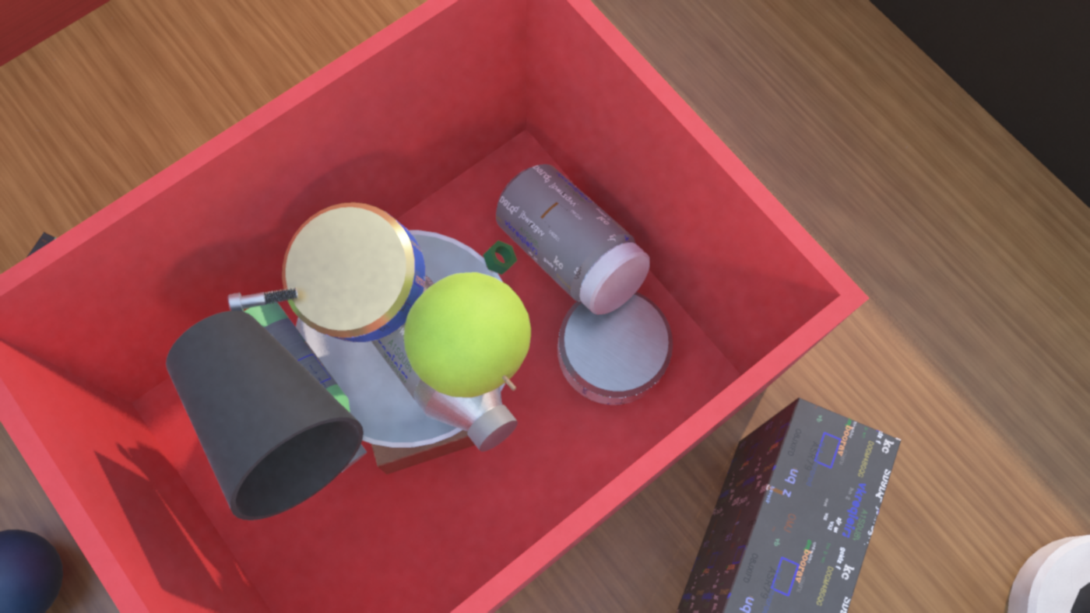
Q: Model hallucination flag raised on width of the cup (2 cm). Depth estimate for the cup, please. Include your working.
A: Real size ≈ 6.8 cm
Opposite edges: (198, 436), (318, 381)
Size in the image = √((318 − 198)² + (436 − 381)²) = 132 px
Focal length ≈ 920 px
Depth = focal length × real size ÷ size in the image = 920 × 6.8 ÷ 132 = 47.4 cm
